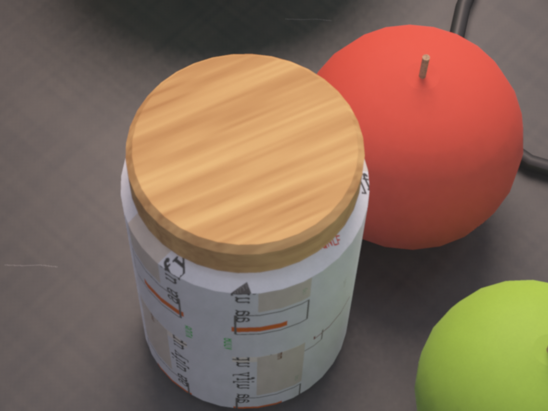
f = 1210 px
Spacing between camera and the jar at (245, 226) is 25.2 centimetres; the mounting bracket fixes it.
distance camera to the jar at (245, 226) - 25.2 centimetres
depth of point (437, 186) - 30.8 centimetres
